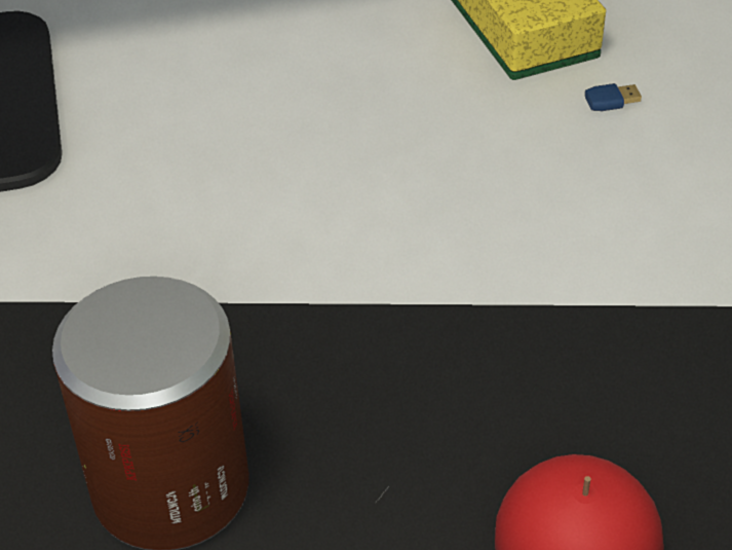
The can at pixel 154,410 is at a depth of 562 mm.
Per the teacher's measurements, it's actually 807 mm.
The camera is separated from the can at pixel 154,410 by 807 mm.
